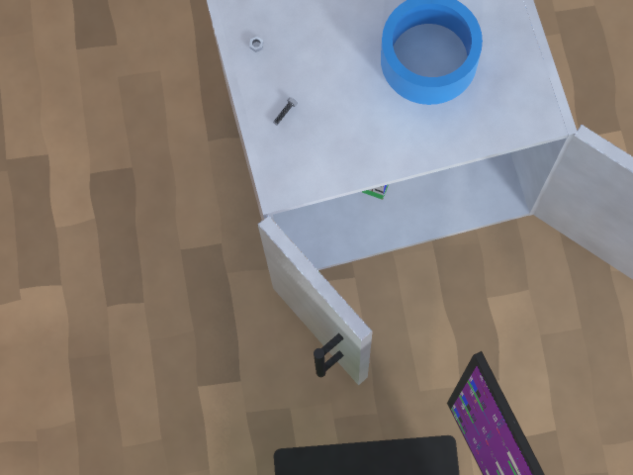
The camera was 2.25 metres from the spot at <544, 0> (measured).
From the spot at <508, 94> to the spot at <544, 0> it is 0.52 metres.
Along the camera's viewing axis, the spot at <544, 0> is 2.25 metres out.
